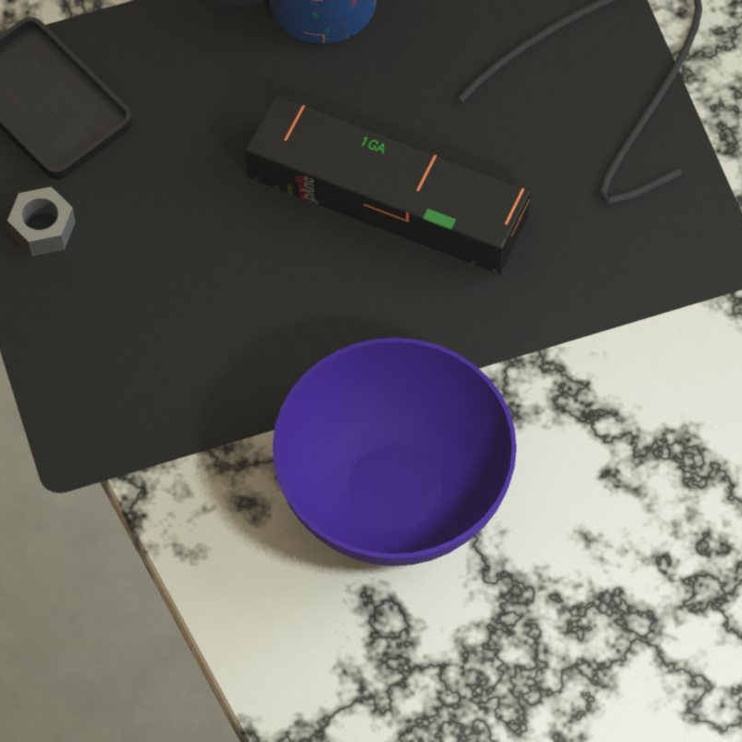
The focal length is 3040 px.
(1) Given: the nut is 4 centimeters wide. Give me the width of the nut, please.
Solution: 4 centimeters
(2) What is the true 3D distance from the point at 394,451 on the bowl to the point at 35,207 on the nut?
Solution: 28 centimeters
